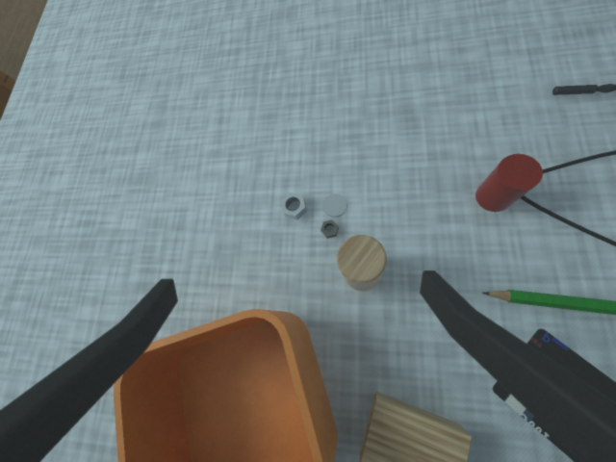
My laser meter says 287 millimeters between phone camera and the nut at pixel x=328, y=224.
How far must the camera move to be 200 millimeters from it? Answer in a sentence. That would be 87 millimeters.
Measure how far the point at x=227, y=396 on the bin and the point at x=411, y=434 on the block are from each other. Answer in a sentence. As the crow flies, the point at x=227, y=396 on the bin to the point at x=411, y=434 on the block is 154 millimeters.
